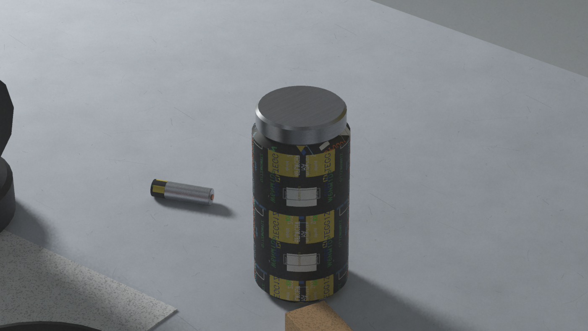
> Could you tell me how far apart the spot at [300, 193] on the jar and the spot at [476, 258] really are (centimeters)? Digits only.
17.7
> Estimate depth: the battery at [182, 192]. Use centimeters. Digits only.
133.9
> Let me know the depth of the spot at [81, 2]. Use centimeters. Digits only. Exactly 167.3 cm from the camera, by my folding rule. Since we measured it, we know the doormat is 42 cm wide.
167.3
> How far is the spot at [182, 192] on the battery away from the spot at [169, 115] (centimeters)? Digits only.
15
